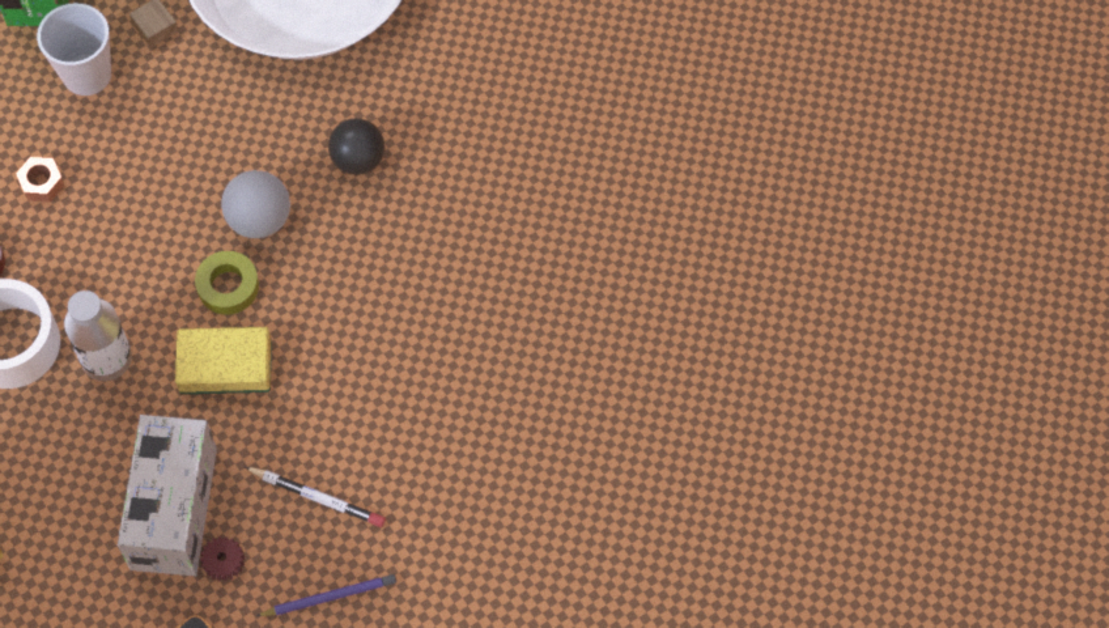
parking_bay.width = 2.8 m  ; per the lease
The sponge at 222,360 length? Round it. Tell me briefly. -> Probably 0.1 m.
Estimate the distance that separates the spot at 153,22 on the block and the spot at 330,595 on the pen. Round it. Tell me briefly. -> It's about 0.6 m.
